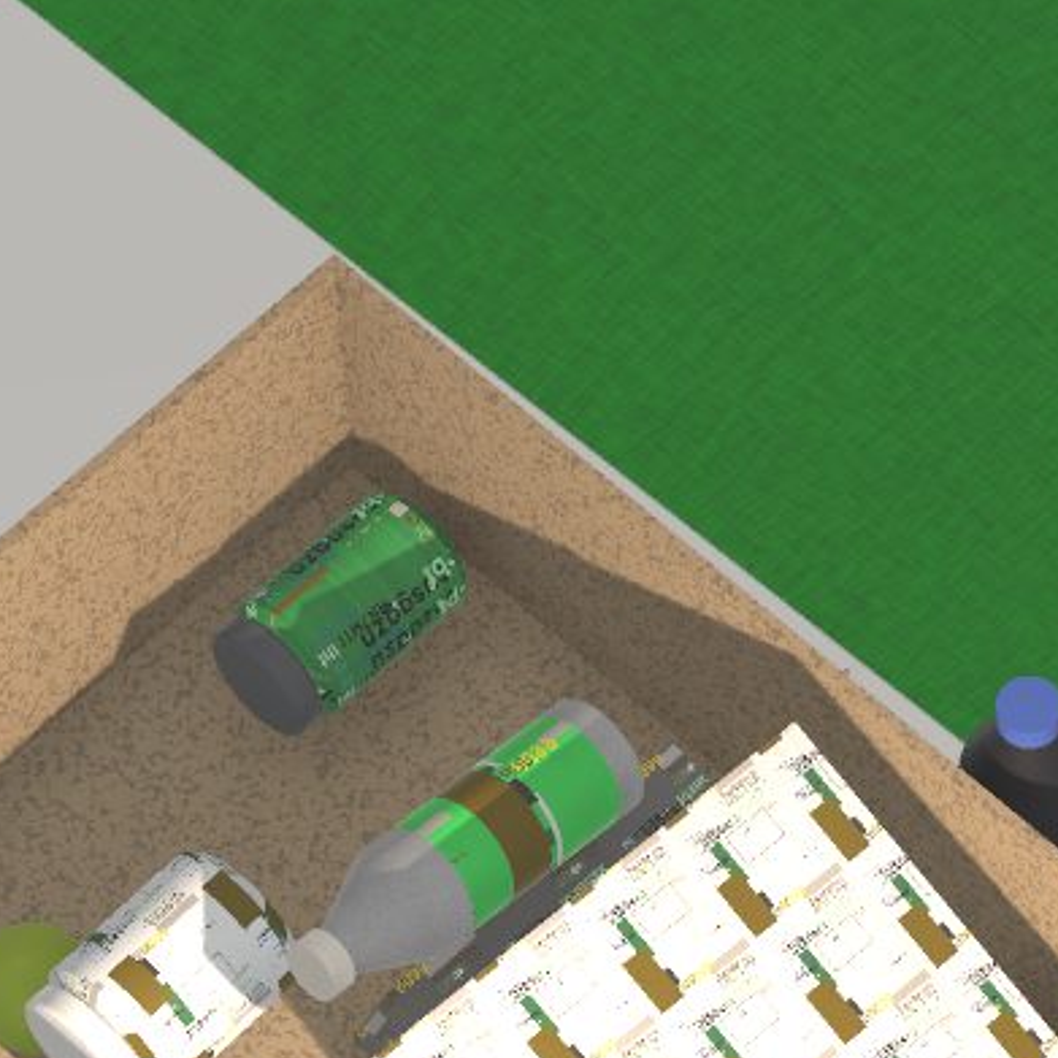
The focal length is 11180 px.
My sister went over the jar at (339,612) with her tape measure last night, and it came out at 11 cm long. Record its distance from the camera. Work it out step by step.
Actual size = 11.0 cm (given)
Edges: (242, 698), (439, 528)
Size in the image = sqrt((439 - 242)^2 + (698 - 528)^2) = 260 px
Depth = focal length * actual size / size in the image = 11180 * 11.0 / 260 = 473.0 cm
